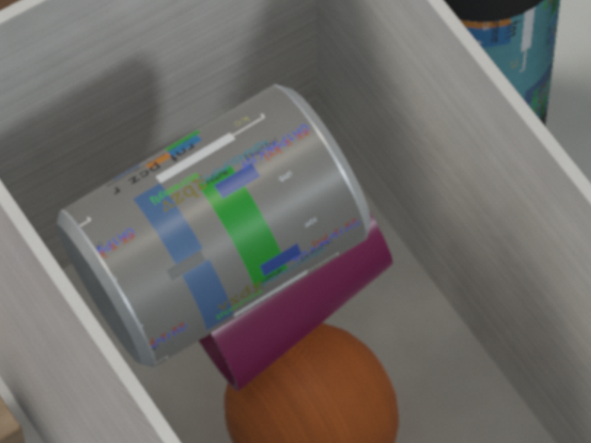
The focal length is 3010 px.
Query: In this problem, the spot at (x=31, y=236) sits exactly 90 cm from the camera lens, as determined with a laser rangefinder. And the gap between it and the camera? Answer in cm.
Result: 90 cm
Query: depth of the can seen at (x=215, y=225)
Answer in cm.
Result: ~91.2 cm
